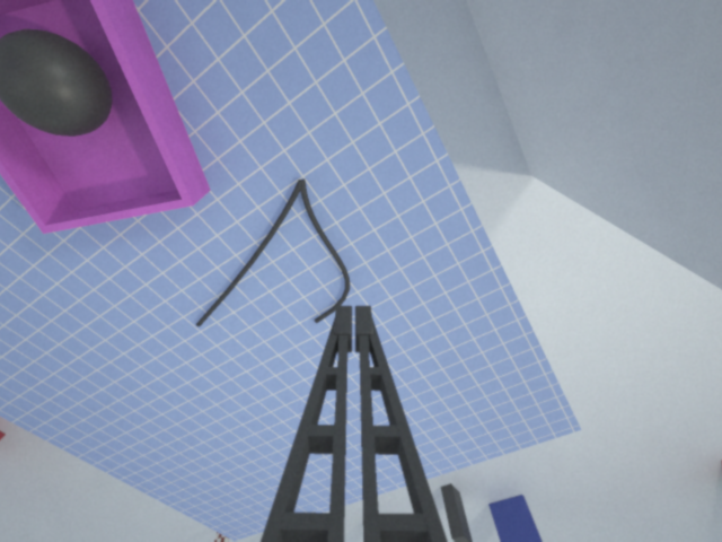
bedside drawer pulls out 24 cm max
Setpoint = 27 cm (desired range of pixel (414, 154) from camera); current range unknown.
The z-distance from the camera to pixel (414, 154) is 30 cm.
